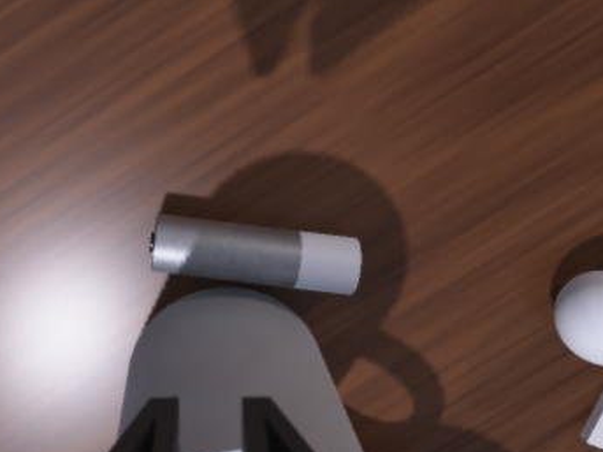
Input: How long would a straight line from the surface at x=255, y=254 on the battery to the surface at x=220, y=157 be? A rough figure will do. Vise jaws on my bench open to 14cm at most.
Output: about 3cm
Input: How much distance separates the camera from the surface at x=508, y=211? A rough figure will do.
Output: about 25cm
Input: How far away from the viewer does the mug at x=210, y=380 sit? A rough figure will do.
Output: about 18cm
